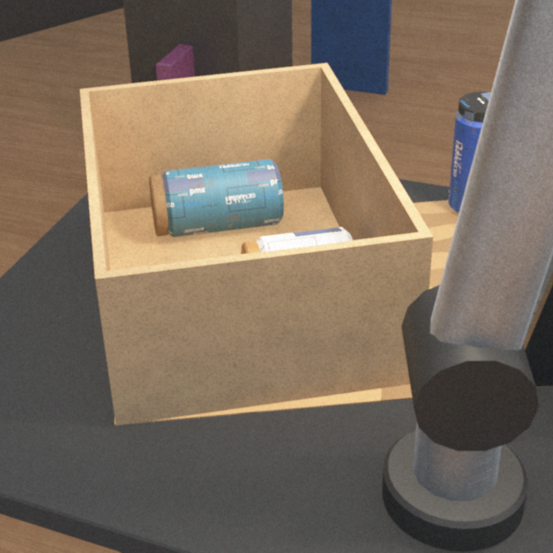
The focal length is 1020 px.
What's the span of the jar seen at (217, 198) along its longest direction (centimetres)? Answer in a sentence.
Along its longest axis, the jar seen at (217, 198) measures 15.4 centimeters.
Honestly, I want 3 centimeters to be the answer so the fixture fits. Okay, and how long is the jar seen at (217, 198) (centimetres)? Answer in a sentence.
The overall length of the jar seen at (217, 198) works out to 15.4 centimeters.
